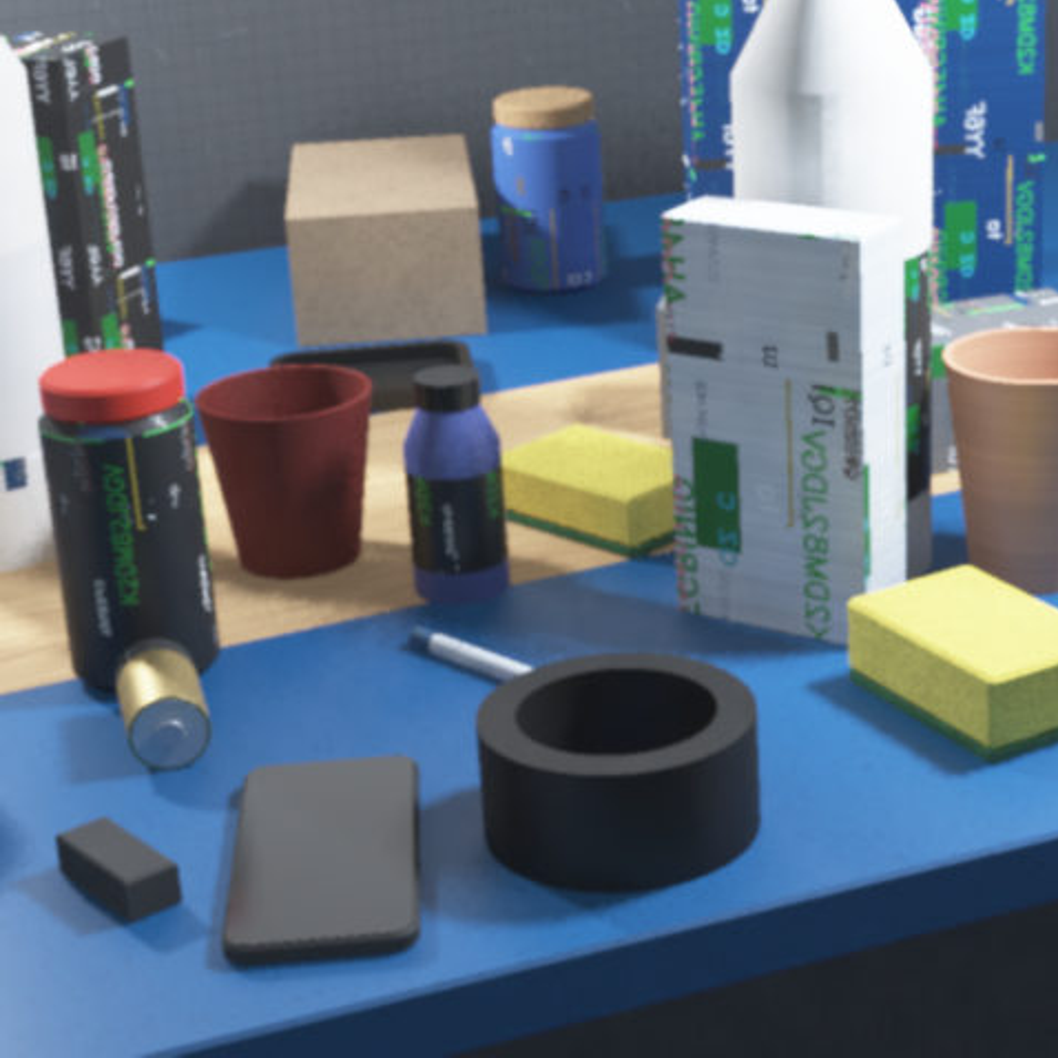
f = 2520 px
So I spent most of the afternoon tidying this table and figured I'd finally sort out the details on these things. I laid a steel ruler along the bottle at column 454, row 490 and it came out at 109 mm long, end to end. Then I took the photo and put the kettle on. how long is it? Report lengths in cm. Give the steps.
True size ≈ 10.9 cm (from the question)
No estimate is needed, so the answer is 10.9 cm.
